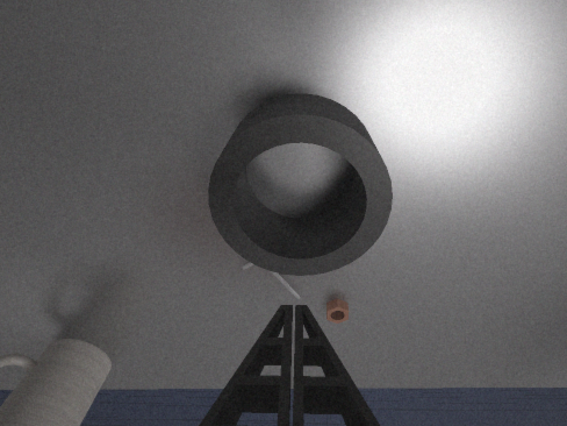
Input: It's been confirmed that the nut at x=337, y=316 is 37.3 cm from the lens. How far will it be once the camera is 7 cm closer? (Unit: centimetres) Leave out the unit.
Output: 30.3
